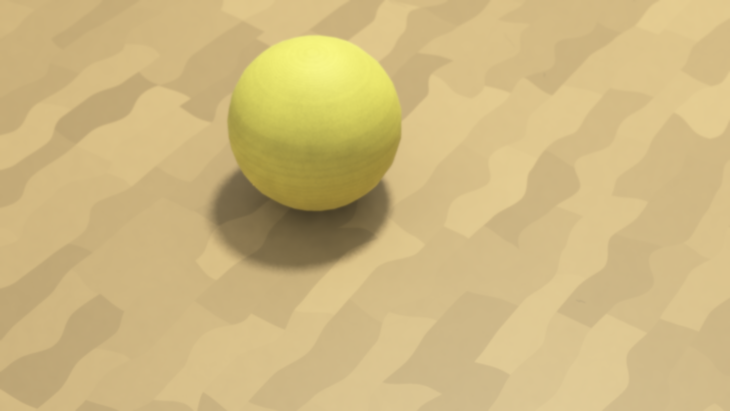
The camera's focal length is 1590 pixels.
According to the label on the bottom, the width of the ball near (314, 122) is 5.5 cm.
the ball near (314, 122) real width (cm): 5.5
